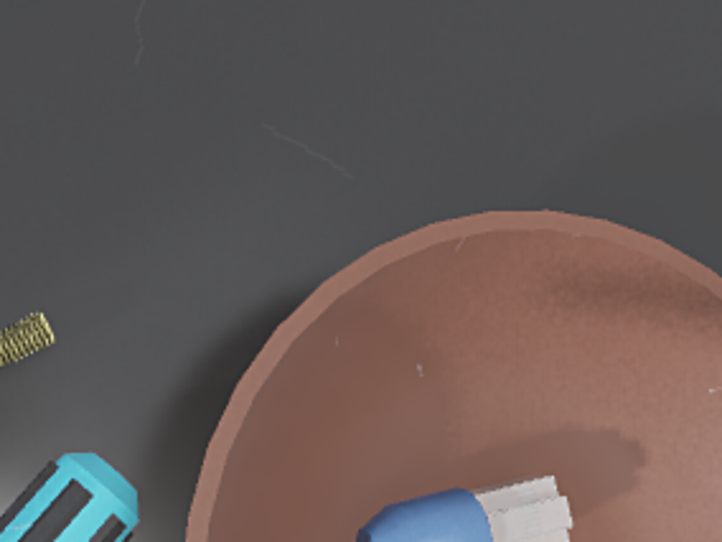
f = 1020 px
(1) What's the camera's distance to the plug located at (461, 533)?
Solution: 16.2 cm.
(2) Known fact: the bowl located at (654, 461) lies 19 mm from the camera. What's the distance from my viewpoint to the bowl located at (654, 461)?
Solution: That 19 mm doesn't fit this picture. I'd estimate 19 cm.
